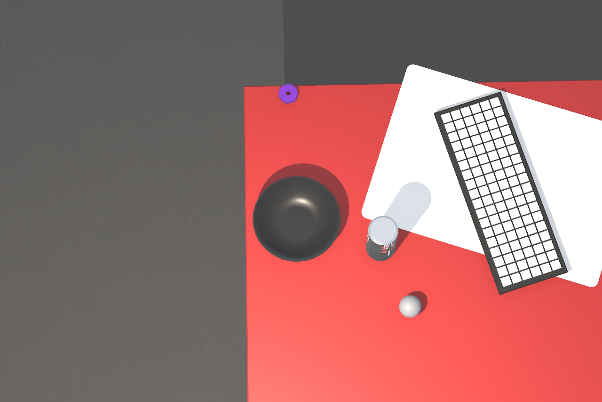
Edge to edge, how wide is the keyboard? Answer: ~0.4 ft.
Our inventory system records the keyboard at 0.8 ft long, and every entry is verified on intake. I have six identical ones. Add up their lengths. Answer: 4.8 ft.
